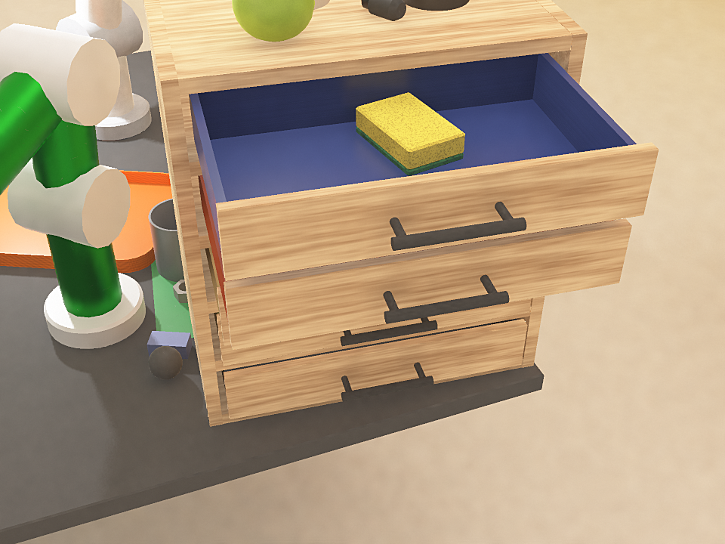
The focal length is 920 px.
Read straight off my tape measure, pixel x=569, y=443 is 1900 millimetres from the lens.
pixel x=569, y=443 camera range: 1900 millimetres
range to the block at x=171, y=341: 1187 millimetres
